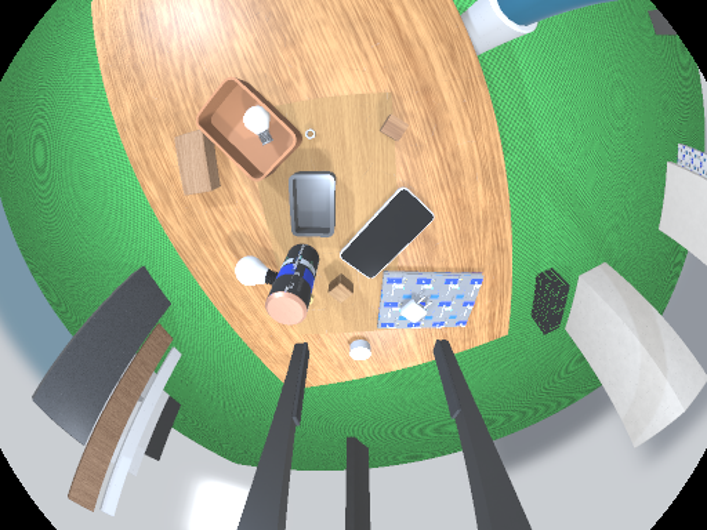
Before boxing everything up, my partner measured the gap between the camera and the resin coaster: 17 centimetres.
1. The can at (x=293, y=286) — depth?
28.9 centimetres.
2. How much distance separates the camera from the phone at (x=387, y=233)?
37.1 centimetres.
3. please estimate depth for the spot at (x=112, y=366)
77.9 centimetres.
